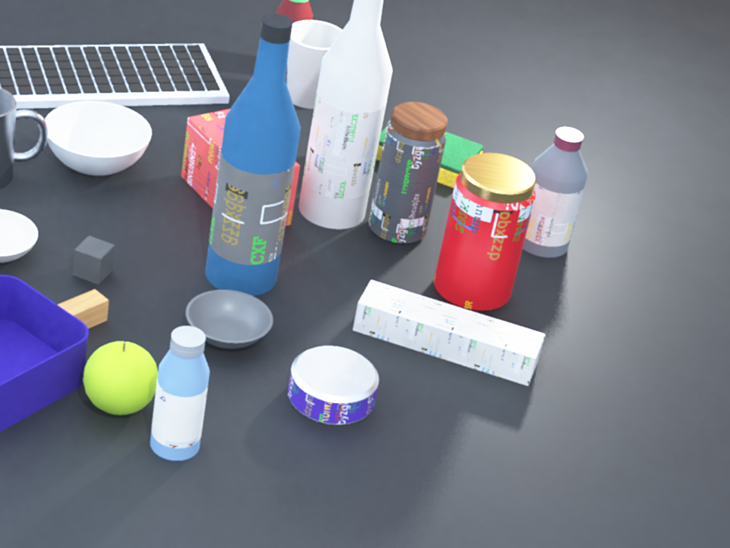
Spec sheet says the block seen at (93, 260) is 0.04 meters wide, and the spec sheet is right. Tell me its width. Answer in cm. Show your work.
Physical size ~ 4.0 cm (your figure)
Answer: 4.0 cm
